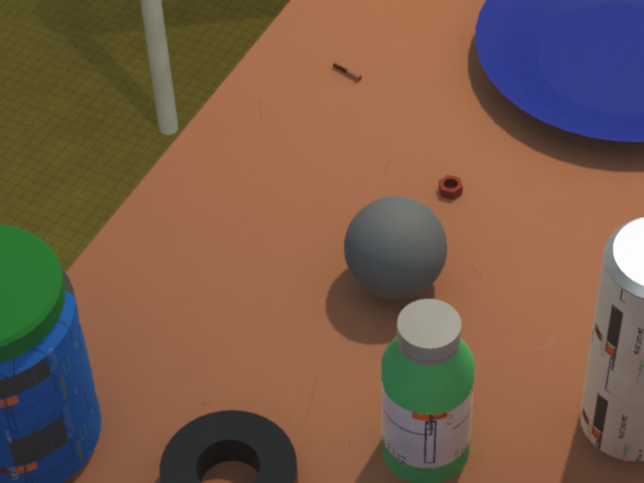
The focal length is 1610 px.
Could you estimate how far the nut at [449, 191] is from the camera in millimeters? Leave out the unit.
942
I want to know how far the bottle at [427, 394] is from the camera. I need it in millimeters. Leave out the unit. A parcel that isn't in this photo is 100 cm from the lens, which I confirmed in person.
761
